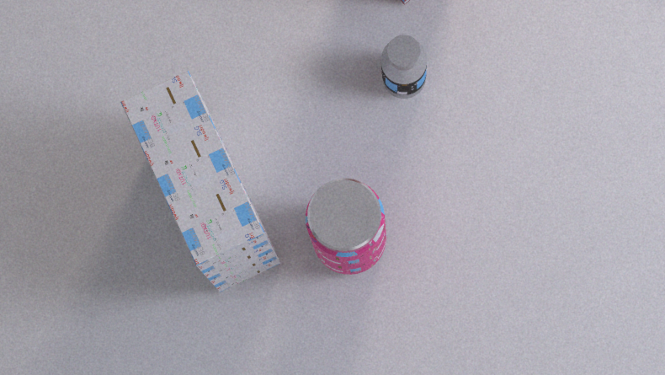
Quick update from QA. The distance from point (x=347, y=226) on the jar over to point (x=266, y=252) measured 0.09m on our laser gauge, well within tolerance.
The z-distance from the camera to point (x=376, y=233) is 1.53m.
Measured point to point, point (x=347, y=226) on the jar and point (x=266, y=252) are 0.09m apart.
